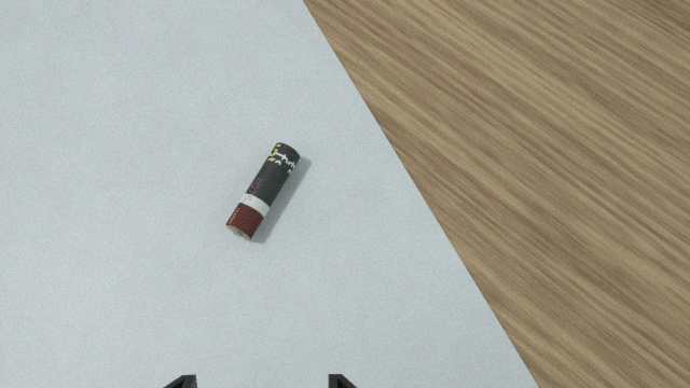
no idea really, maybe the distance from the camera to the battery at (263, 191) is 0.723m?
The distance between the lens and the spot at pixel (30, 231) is 0.268m.
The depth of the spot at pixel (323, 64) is 0.303m.
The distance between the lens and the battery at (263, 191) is 0.258m.
